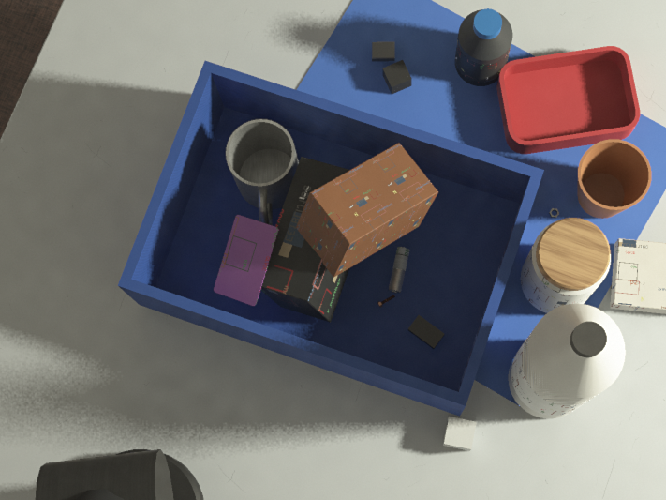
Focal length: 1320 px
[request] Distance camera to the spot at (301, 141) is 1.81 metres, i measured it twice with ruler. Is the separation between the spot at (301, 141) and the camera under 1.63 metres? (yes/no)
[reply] no
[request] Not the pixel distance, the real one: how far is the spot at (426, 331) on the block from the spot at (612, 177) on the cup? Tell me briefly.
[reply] I get 0.33 metres.
